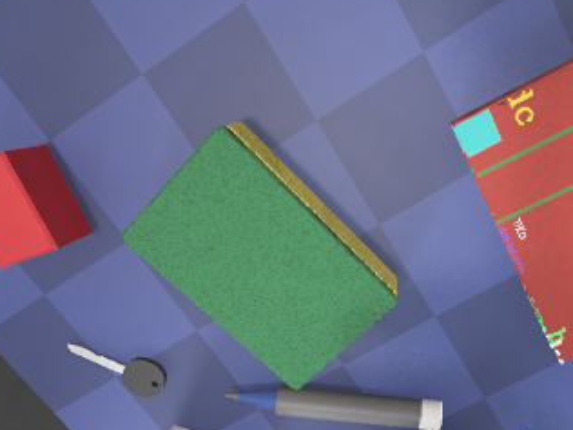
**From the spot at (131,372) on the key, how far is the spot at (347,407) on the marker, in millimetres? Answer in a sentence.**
From the spot at (131,372) on the key to the spot at (347,407) on the marker it is 125 mm.

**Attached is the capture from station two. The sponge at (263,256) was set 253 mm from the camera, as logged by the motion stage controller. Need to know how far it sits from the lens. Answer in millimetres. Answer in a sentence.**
The distance between the lens and the sponge at (263,256) is 253 mm.

